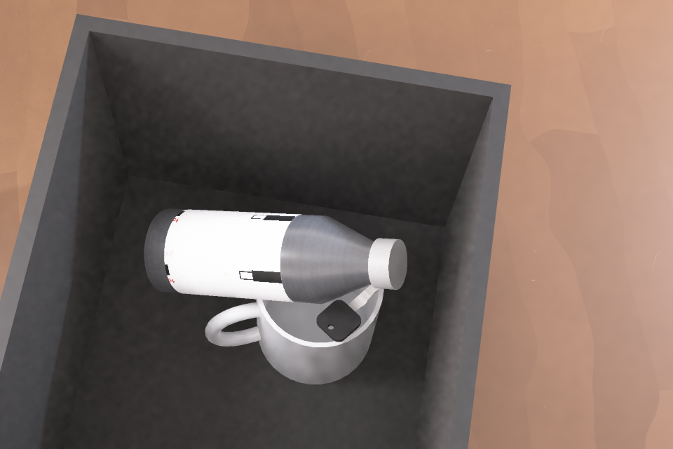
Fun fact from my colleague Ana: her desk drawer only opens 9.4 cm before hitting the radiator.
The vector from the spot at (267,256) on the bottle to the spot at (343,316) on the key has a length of 7.7 cm.
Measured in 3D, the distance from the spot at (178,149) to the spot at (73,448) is 21.9 cm.
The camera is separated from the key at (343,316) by 79.6 cm.
